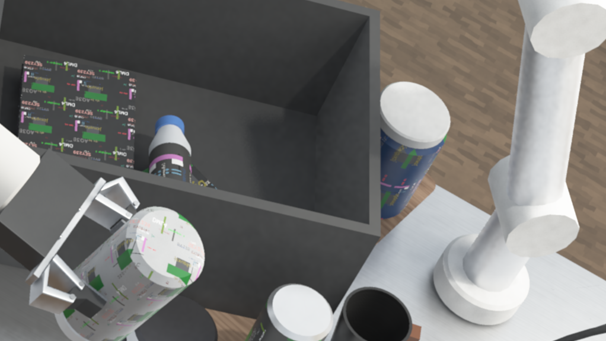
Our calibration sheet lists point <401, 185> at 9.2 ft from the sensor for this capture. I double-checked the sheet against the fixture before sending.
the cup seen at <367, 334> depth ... 8.9 ft
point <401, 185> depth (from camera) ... 9.2 ft
